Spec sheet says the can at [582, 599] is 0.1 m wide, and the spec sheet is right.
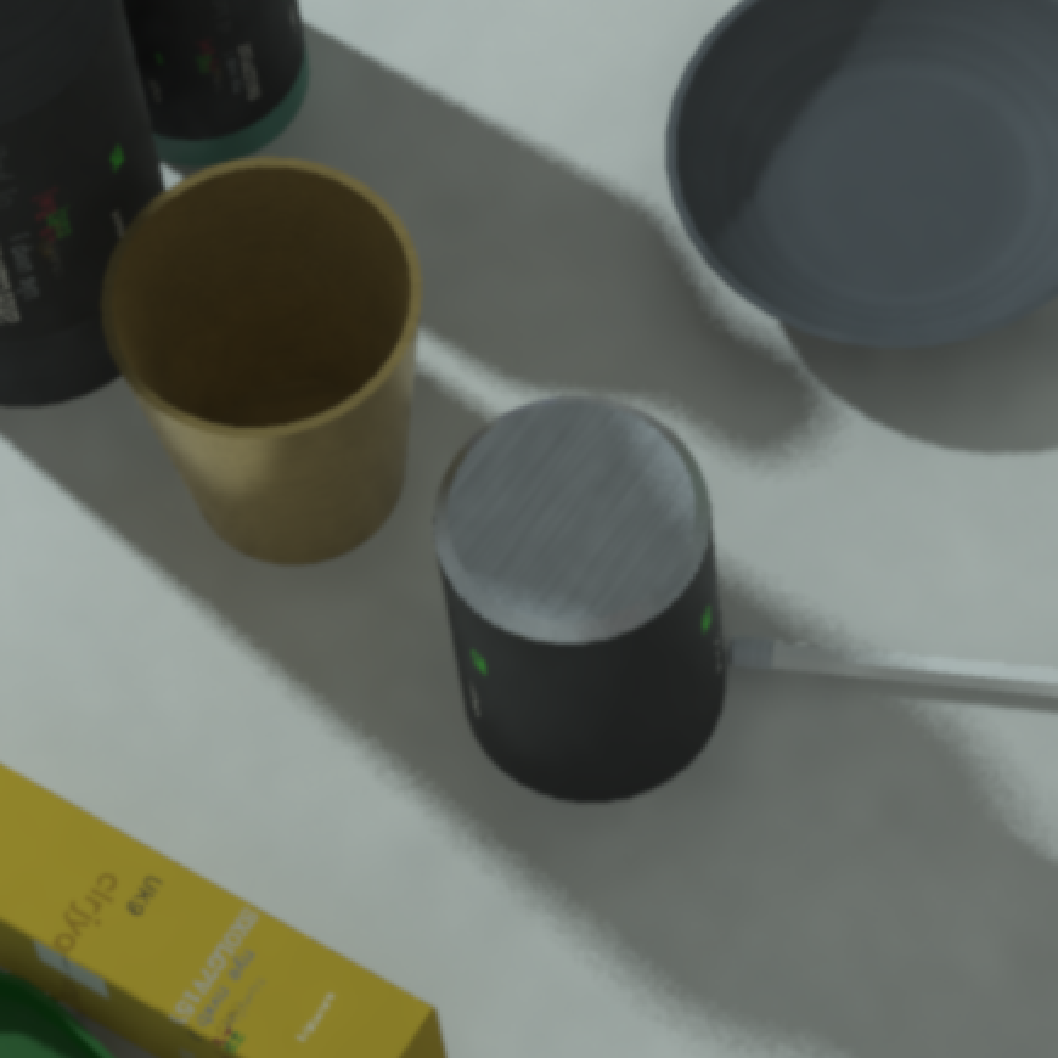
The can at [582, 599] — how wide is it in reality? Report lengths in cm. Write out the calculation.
Physical span = 10.0 cm, as given
Answer: 10.0 cm
